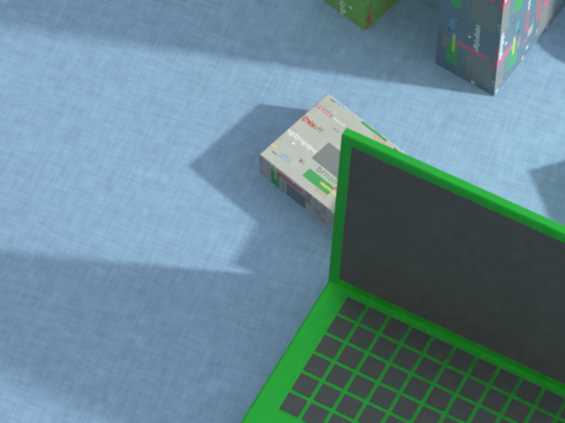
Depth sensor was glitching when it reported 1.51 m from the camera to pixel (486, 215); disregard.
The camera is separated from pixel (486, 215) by 1.91 m.
